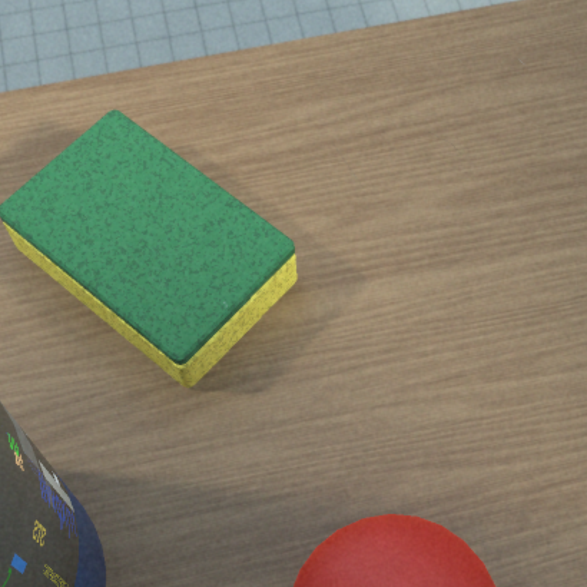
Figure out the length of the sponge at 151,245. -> 3.6 in.
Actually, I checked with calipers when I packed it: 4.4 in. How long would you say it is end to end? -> 4.4 in.
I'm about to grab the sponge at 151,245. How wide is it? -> 2.9 in.
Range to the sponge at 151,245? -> 17.1 in.
